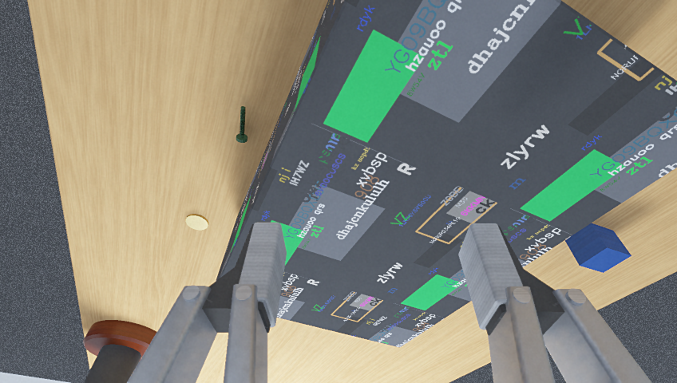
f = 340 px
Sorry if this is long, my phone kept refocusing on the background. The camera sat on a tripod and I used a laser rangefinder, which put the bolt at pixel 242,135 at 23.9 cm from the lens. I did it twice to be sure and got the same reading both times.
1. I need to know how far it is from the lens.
23.9 cm
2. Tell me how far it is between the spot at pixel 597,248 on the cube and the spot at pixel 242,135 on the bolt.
Approximately 30.1 cm
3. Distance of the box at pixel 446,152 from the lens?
Approximately 14.9 cm
